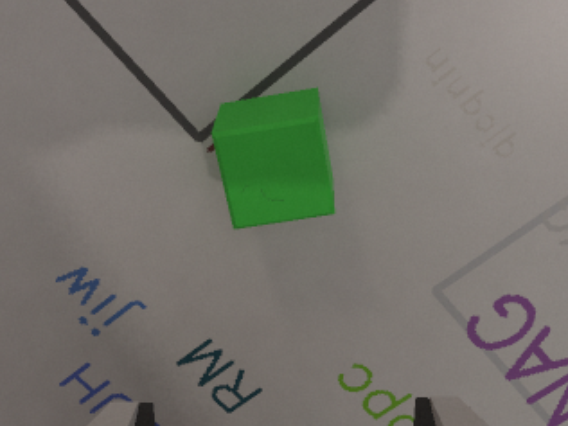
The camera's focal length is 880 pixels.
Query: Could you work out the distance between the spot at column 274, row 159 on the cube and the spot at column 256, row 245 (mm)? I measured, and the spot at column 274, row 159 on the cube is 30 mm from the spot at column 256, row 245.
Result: 30
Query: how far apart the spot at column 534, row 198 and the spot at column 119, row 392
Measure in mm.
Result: 92
